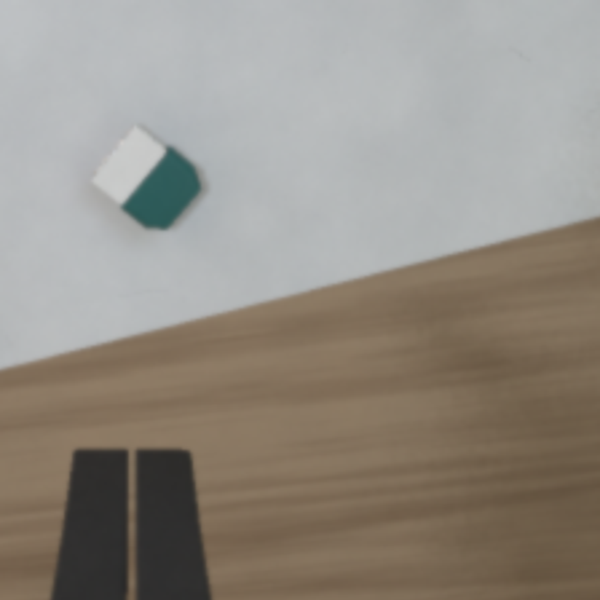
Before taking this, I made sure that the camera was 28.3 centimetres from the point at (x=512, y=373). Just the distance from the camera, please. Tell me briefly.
28.3 centimetres.
